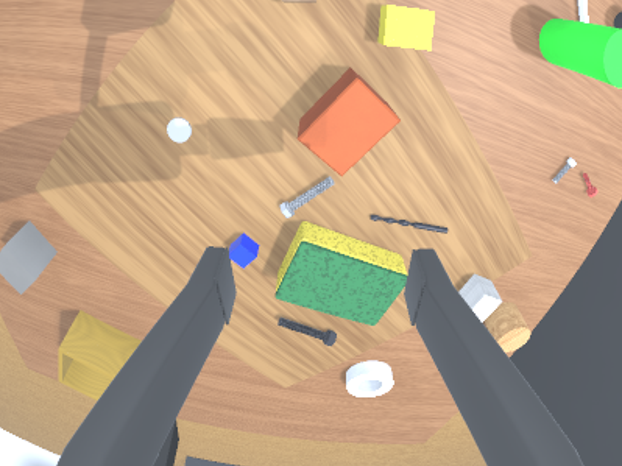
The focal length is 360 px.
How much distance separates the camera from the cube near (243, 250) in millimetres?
In camera coordinates, the cube near (243, 250) has a depth of 310mm.
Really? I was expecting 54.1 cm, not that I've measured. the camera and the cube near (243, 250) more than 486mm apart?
no
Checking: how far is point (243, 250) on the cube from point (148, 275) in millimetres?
The vector from point (243, 250) on the cube to point (148, 275) has a length of 124mm.
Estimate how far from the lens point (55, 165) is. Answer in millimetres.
In camera coordinates, point (55, 165) has a depth of 284mm.
